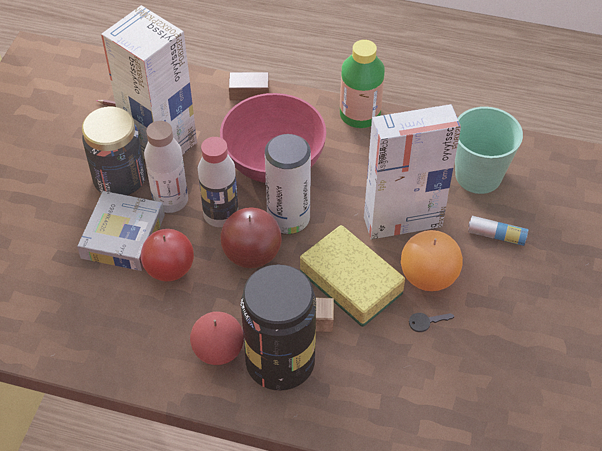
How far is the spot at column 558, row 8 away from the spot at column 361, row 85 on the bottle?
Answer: 1496 millimeters
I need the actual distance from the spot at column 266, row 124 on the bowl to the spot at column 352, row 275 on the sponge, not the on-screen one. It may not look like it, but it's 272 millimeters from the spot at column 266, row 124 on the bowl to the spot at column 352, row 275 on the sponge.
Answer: 272 millimeters
